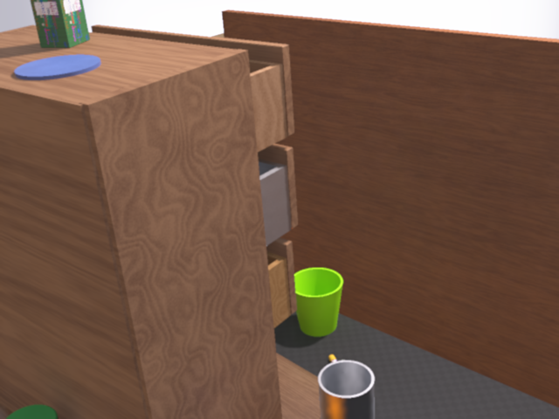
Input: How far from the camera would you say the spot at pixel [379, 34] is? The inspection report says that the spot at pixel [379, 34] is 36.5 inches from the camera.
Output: 36.5 inches
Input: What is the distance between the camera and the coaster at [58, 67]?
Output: roughly 21.9 inches
